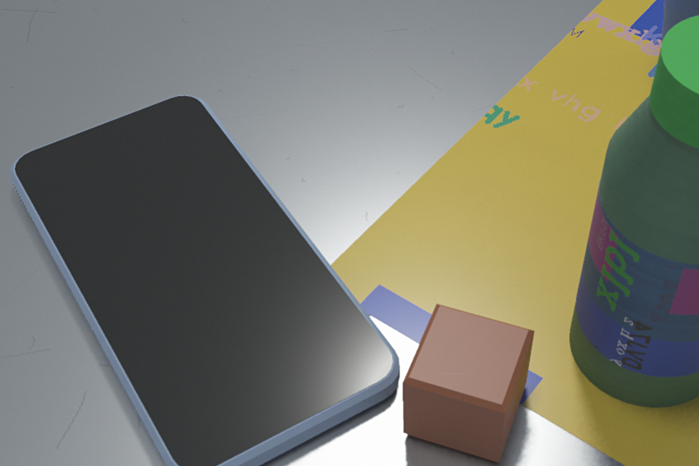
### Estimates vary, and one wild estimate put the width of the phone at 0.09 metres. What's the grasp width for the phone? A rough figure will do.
0.07 metres, roughly.

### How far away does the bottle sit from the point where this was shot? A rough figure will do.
0.21 metres or so.

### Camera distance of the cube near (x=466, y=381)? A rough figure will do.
That's 0.24 metres.

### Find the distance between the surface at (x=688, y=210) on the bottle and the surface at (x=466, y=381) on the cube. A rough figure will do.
Close to 0.07 metres.

